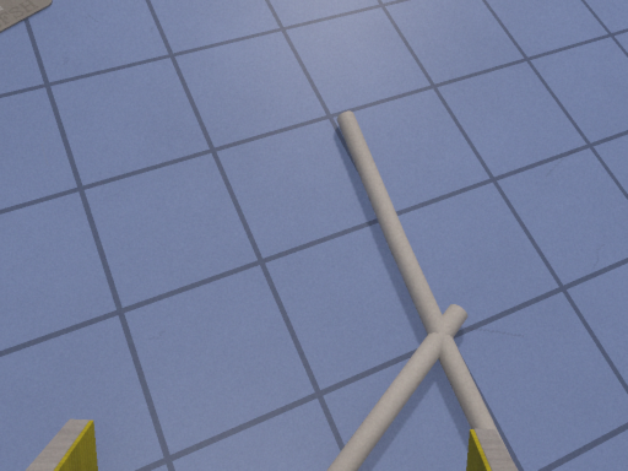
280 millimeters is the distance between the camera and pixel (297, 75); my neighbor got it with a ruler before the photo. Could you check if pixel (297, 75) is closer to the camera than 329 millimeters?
yes
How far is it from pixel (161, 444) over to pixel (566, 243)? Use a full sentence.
The 3D distance between pixel (161, 444) and pixel (566, 243) comes to 184 millimeters.
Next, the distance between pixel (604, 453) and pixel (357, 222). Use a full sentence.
Taking depth into account, pixel (604, 453) and pixel (357, 222) are 128 millimeters apart.
